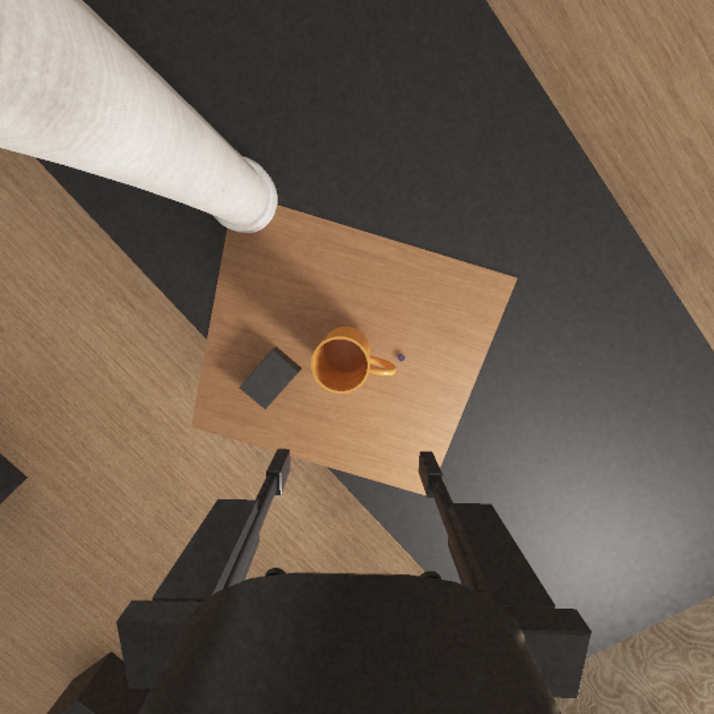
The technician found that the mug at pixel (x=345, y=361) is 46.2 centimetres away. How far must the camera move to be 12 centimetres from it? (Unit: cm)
34.2 centimetres
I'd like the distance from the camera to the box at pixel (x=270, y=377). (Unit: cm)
45.1 centimetres
